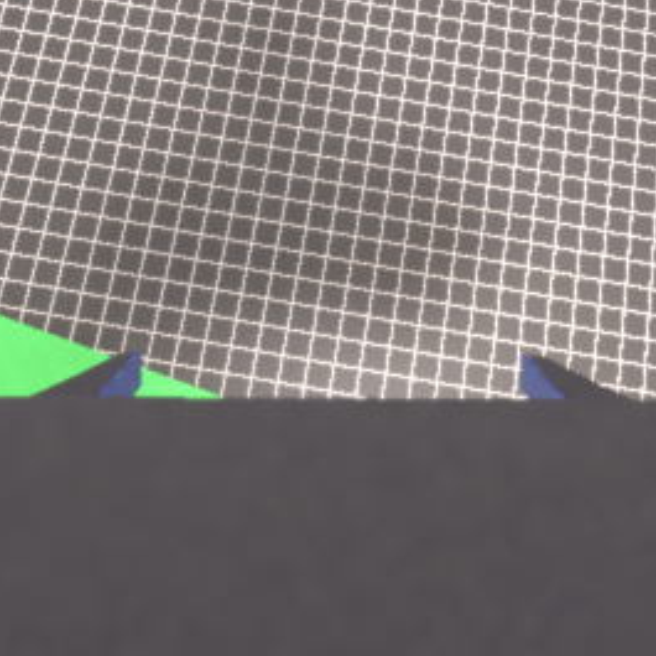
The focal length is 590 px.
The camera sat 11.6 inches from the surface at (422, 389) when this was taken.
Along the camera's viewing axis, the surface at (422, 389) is 11.6 inches out.
